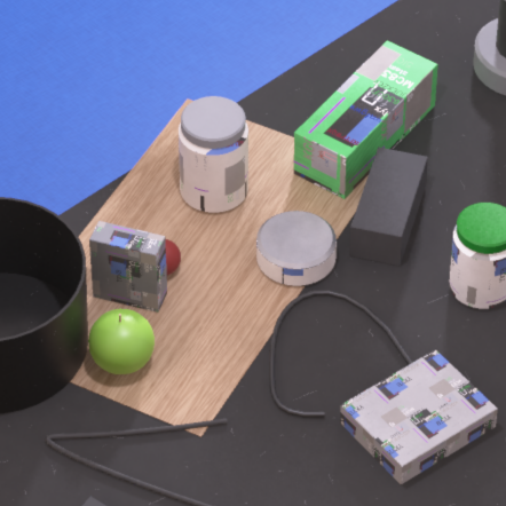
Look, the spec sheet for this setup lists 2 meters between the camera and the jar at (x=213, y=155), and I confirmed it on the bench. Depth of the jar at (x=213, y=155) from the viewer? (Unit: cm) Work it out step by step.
Depth ~ 200.0 cm (as stated)
So the depth is 200.0 cm.
